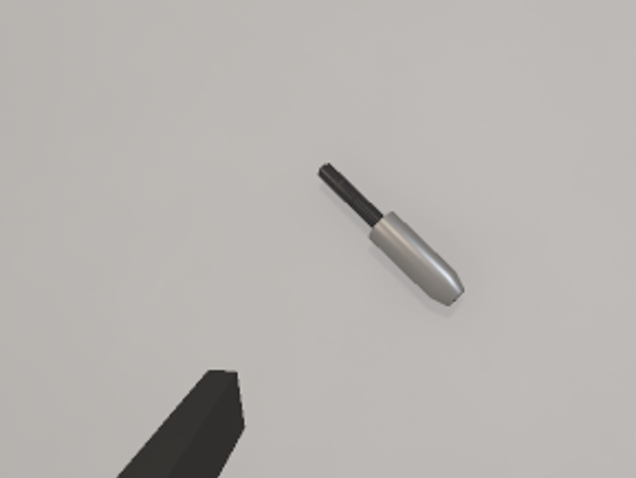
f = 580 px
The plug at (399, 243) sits 204 mm from the camera.
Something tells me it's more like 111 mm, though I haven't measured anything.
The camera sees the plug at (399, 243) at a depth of 204 mm.
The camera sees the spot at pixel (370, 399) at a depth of 210 mm.
